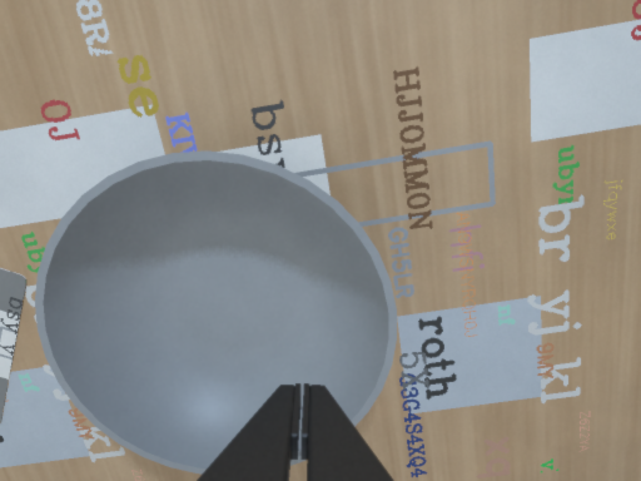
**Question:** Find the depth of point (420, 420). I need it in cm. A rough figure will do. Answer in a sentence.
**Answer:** It's about 21 cm away.

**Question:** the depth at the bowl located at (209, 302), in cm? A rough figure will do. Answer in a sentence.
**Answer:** The camera is 19 cm from the bowl located at (209, 302).

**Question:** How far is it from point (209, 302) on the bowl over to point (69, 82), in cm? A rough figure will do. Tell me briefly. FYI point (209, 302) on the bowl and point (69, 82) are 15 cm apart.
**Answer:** 15 cm, as you mentioned.

